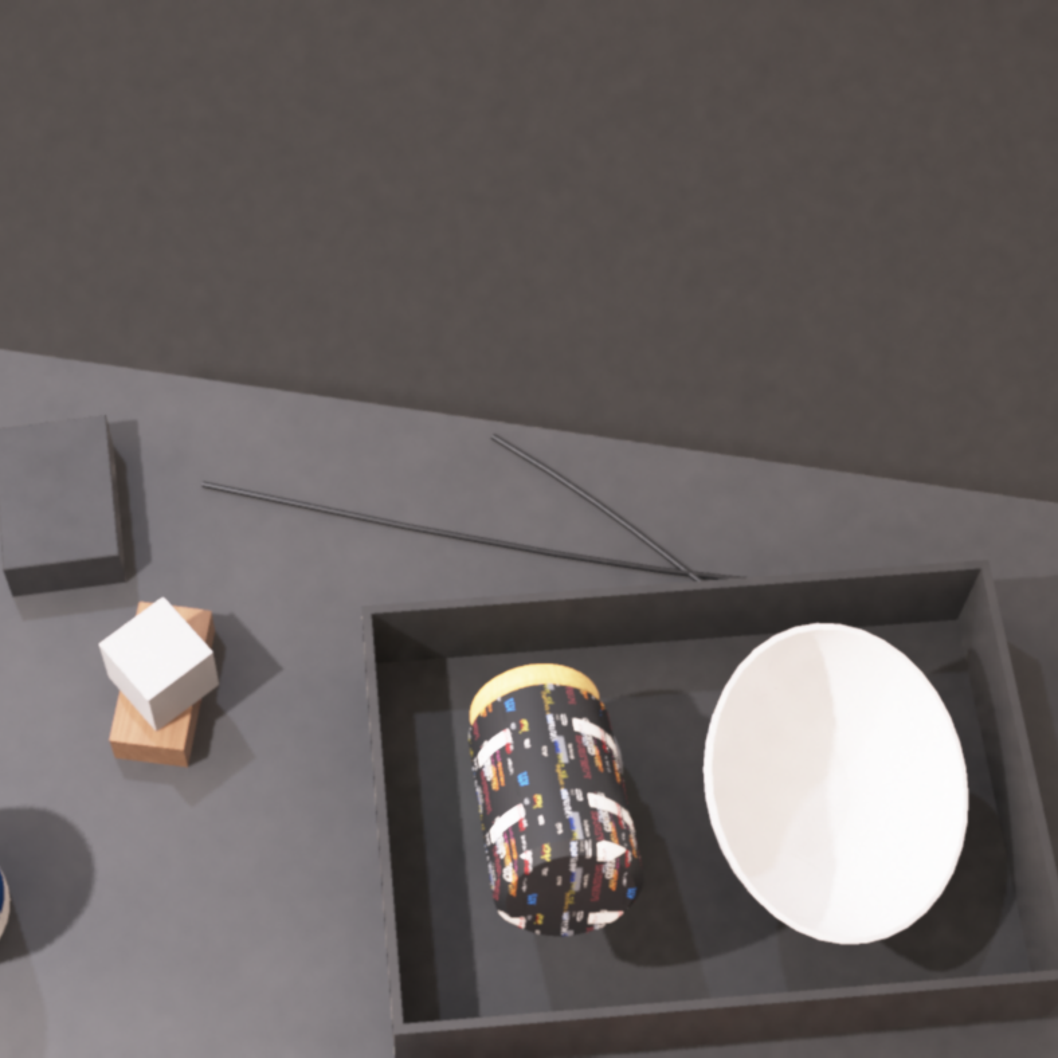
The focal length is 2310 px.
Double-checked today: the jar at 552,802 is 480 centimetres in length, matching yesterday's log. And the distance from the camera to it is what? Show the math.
480 centimetres can't be right, so I'll go by the picture.
Actual span ≈ 15.4 cm
Edges: (520, 667), (578, 933)
Span in the image = √((578 − 520)² + (933 − 667)²) = 272 px
Distance from the camera = focal length × actual span / span in the image = 2310 × 15.4 / 272 = 130.8 cm
